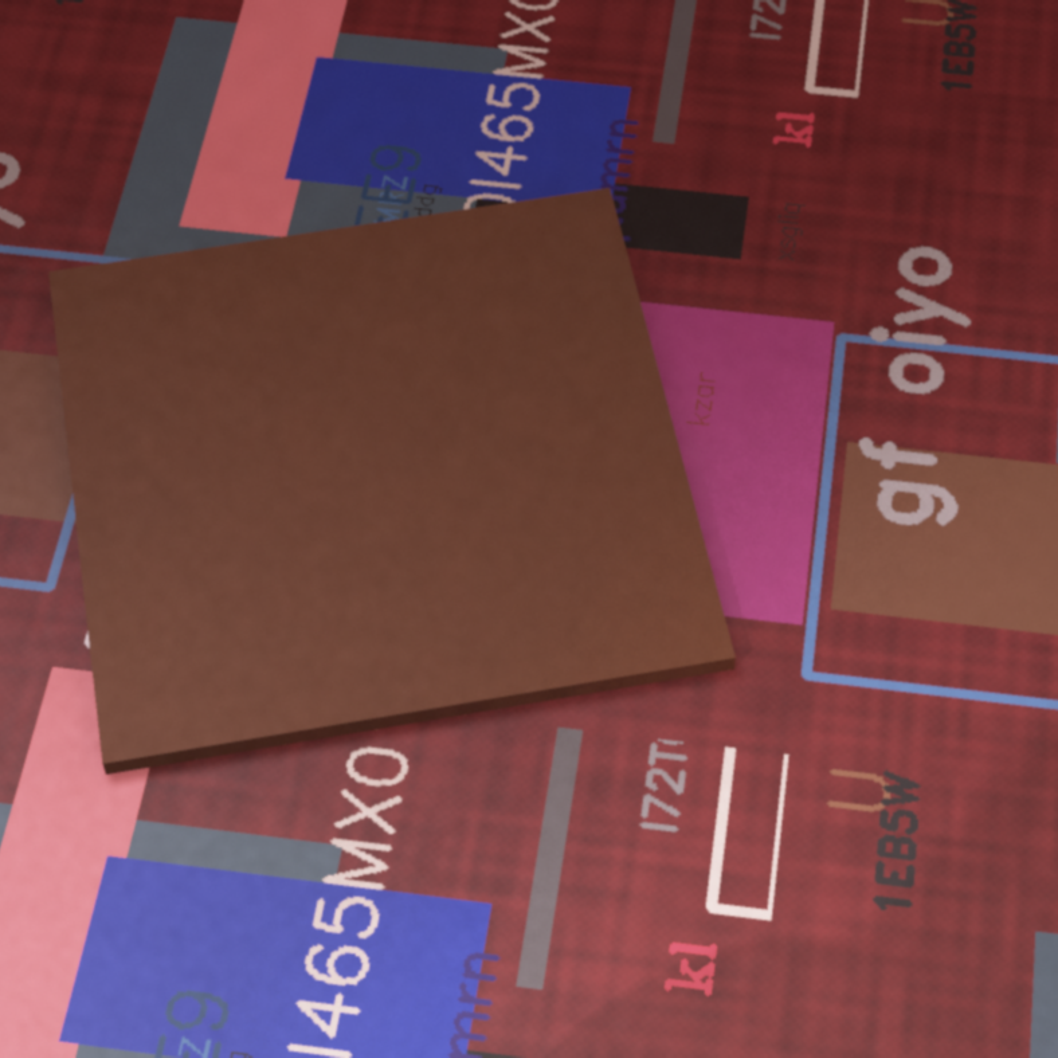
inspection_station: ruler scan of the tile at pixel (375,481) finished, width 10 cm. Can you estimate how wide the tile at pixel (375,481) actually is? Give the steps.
Real span = 10.0 cm (your figure)
Answer: 10.0 cm
